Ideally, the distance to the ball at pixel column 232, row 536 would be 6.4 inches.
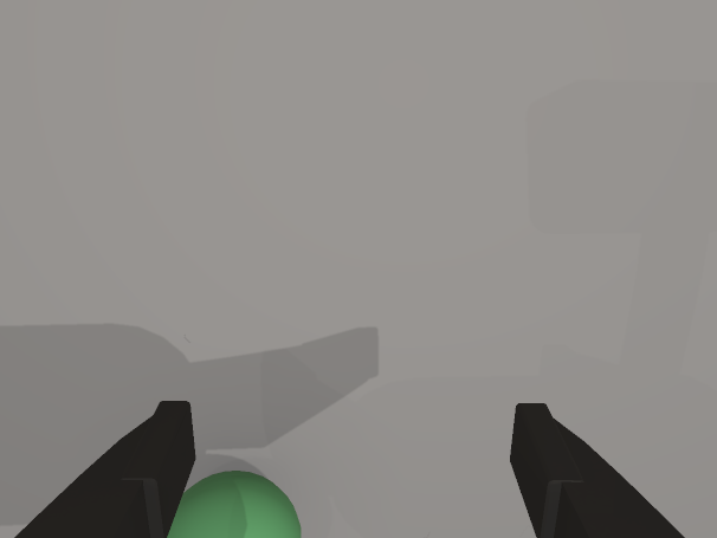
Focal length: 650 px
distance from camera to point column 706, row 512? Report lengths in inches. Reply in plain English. It's about 9.6 inches away.
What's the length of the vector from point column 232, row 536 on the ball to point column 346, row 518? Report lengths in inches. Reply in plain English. Roughly 2.2 inches in a straight line.
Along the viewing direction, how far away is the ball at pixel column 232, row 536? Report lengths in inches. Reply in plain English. About 7.1 inches.
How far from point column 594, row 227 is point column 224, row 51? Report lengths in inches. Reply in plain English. About 4.8 inches.
